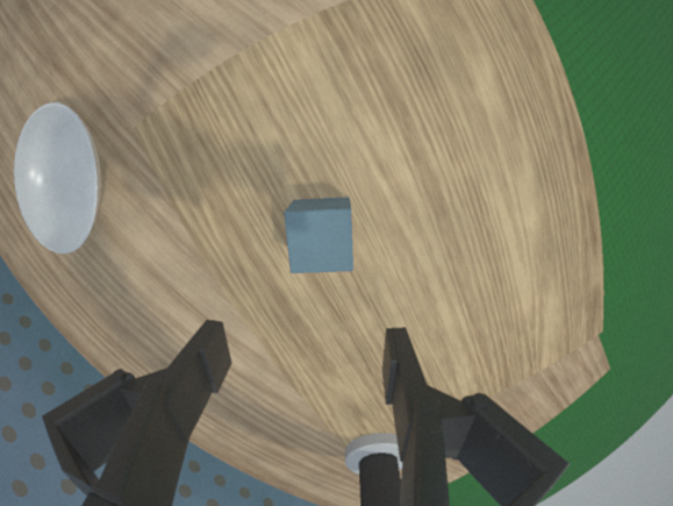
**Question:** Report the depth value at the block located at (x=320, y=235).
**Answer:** 21cm

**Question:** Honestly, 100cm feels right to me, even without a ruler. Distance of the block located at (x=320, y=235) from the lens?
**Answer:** 21cm

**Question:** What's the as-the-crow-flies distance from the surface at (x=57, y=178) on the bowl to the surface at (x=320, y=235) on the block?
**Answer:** 31cm

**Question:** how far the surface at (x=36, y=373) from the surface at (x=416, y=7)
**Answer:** 70cm

